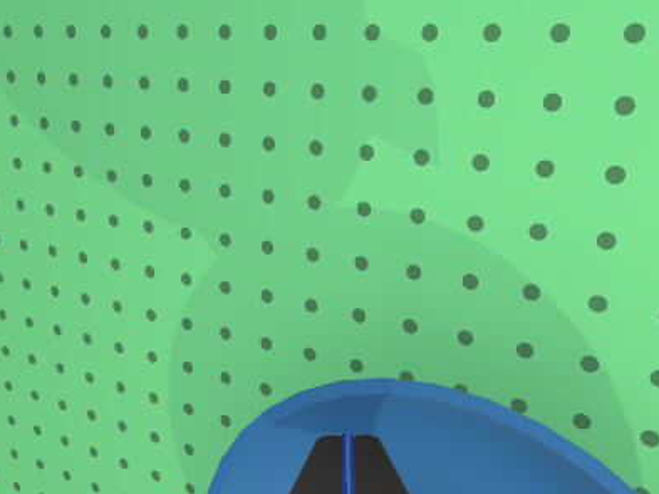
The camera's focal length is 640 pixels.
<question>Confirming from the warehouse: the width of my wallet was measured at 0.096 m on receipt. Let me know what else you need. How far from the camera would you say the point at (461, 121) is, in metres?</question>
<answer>0.12 m</answer>
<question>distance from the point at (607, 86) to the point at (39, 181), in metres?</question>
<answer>0.146 m</answer>
